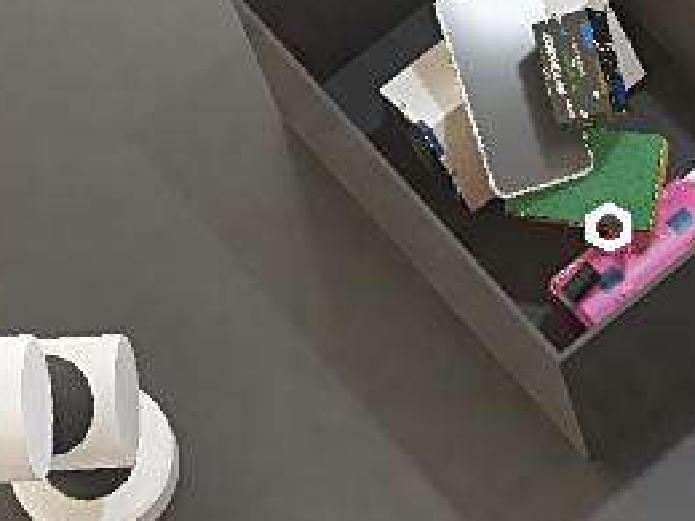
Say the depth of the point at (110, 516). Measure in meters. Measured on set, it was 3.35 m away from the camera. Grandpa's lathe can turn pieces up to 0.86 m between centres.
Depth: 3.35 m.
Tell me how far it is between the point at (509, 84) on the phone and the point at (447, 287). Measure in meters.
Straight line: 0.17 m.
